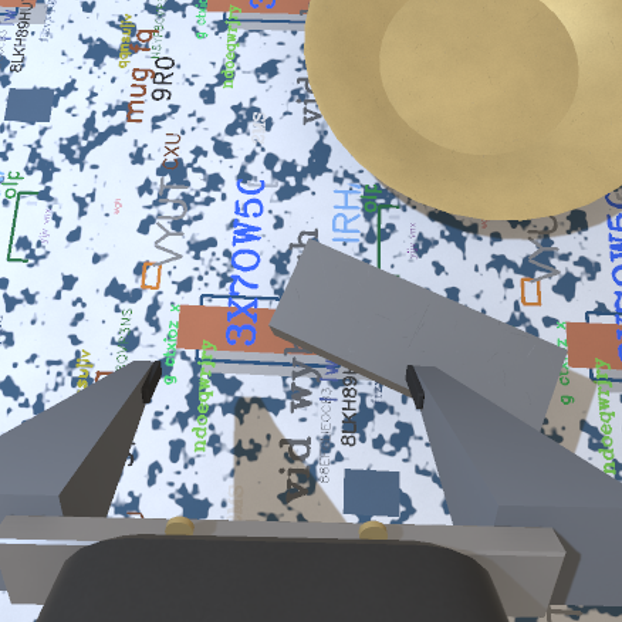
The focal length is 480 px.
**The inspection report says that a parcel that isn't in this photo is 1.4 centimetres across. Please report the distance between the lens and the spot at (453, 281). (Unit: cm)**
Looks like 21.1 centimetres.

